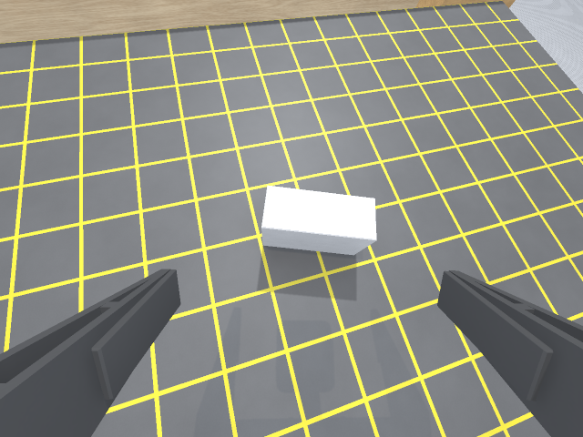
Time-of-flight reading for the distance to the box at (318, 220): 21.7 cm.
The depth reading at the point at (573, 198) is 33.2 cm.
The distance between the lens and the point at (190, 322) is 23.7 cm.
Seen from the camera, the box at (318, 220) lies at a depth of 21.7 cm.
